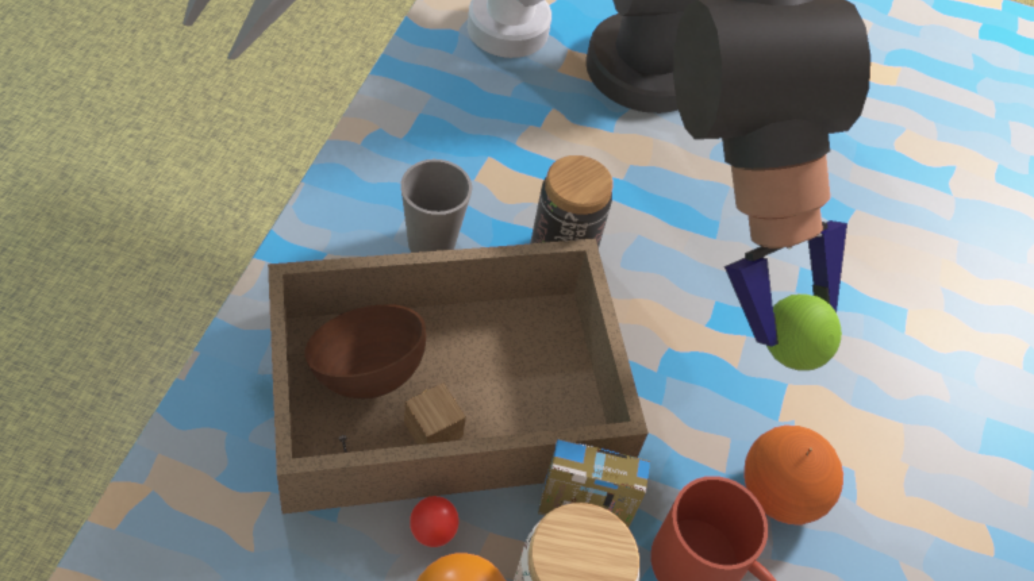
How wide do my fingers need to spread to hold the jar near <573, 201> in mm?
65 mm
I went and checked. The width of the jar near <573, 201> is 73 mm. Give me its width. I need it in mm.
73 mm
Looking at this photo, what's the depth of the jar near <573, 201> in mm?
1118 mm
